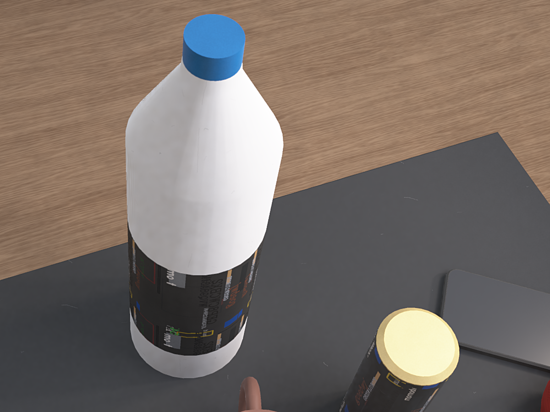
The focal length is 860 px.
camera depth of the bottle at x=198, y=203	459 mm
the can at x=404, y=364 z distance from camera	528 mm
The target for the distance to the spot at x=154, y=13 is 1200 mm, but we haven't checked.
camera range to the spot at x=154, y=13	2137 mm
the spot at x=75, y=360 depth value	645 mm
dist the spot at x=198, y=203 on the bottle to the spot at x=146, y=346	205 mm
